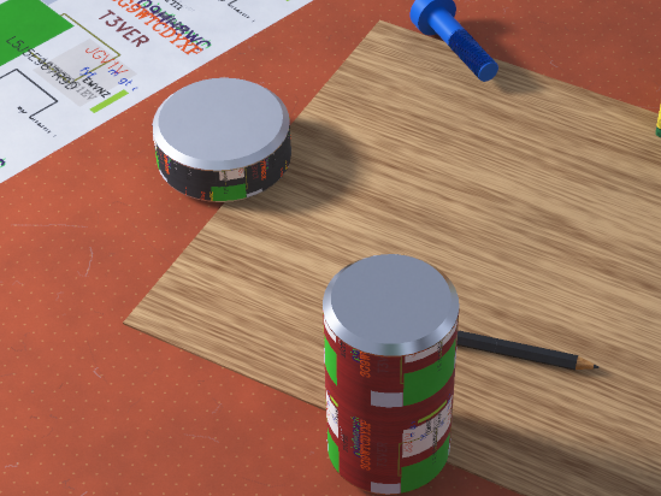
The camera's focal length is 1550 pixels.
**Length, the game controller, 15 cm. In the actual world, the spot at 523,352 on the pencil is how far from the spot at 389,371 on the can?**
approx. 16 cm

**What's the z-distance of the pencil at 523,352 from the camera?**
approx. 87 cm

